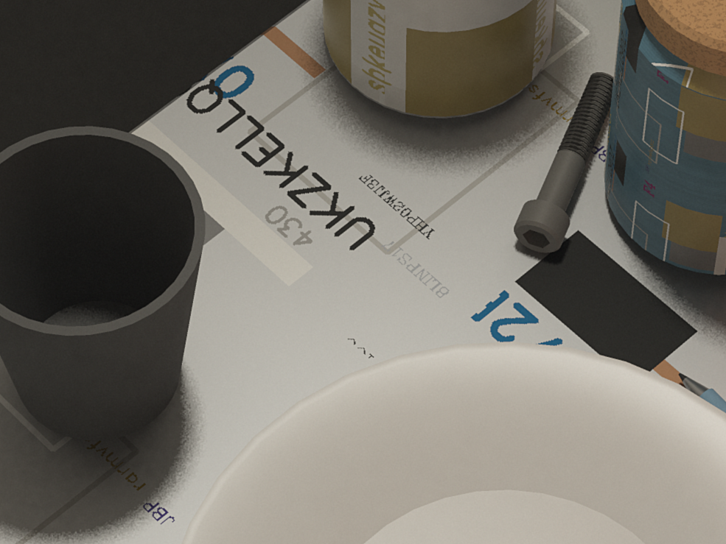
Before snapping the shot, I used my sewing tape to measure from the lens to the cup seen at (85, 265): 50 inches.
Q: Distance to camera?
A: 50 inches
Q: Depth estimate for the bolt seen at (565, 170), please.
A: 51.4 inches
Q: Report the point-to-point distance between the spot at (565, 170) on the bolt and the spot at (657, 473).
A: 5.4 inches
